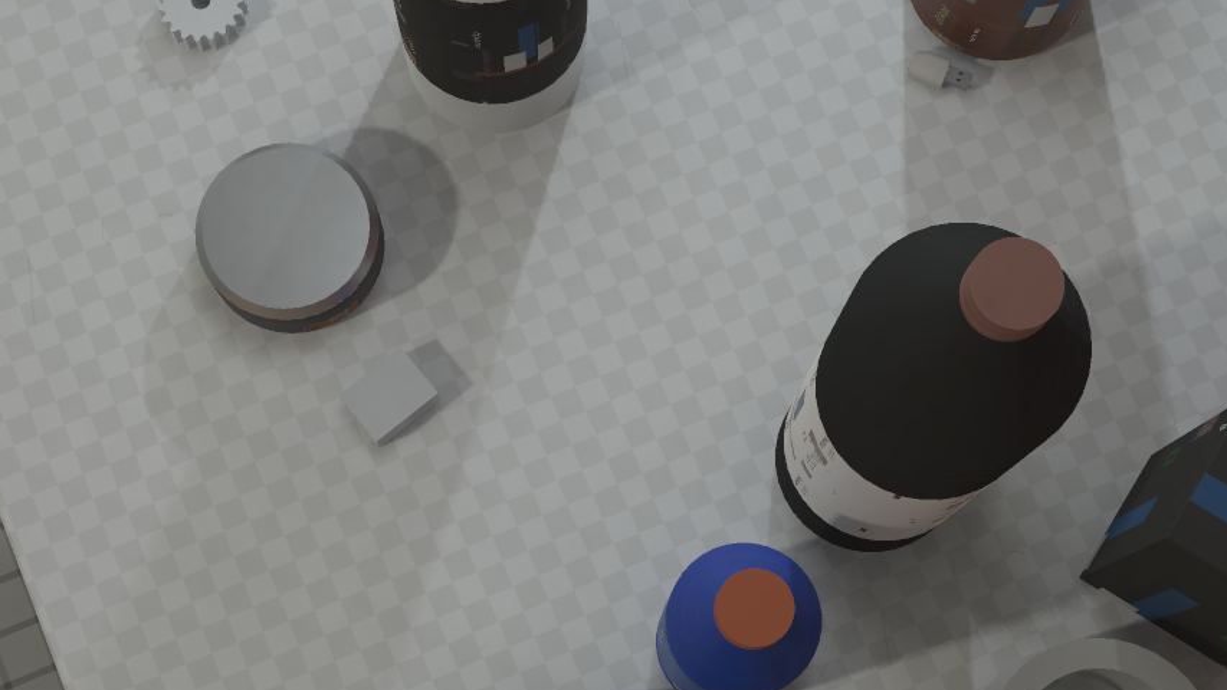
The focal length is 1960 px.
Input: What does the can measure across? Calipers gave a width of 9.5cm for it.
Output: 9.5cm
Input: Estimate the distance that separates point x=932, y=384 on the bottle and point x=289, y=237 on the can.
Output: 40.6cm
